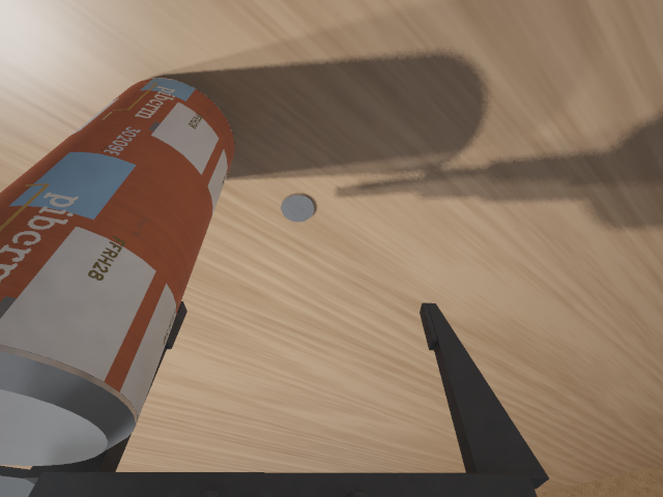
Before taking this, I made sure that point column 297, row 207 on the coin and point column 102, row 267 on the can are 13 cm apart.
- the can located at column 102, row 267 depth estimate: 7 cm
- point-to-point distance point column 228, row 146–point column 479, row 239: 17 cm
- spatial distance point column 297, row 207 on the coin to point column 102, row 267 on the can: 13 cm
